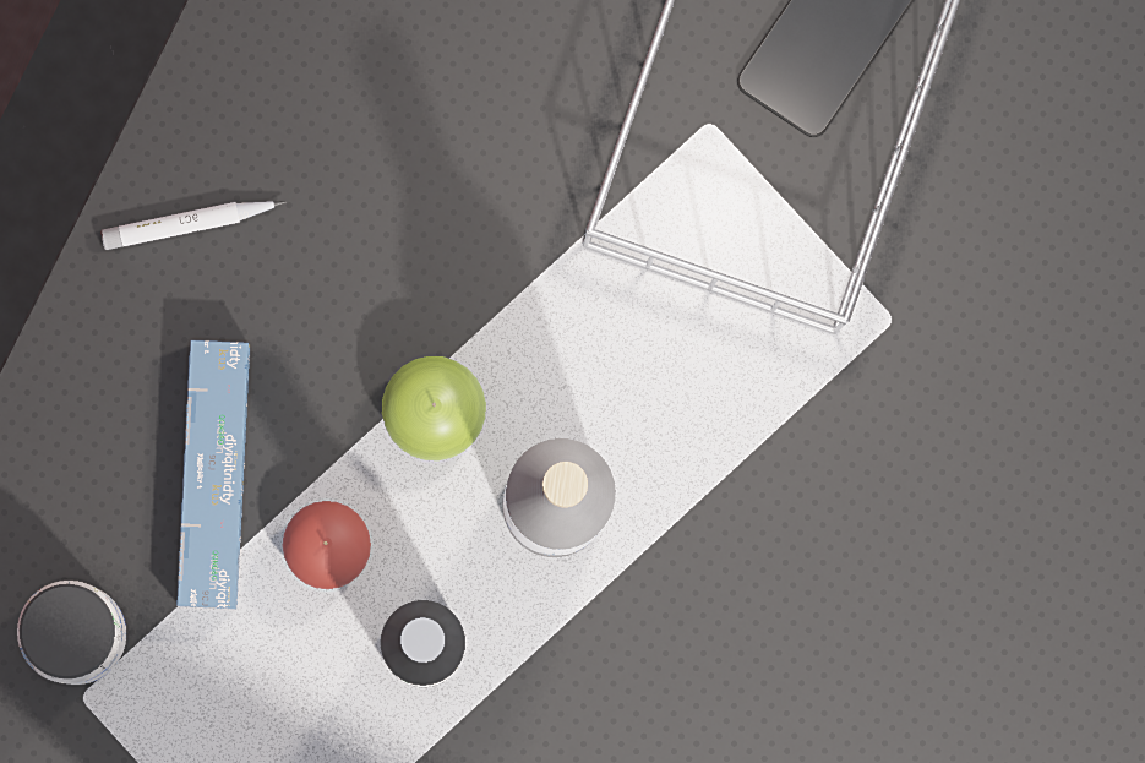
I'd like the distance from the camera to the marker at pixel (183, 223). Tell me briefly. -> Somewhere near 3.63 m.
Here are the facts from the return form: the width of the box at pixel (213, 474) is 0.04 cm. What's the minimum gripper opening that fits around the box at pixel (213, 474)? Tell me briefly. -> It looks closer to 0.04 m, so I'd double-check that 0.04 cm.
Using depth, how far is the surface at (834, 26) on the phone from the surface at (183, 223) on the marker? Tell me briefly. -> That's roughly 0.5 m.
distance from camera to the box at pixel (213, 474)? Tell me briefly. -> Approximately 3.59 m.
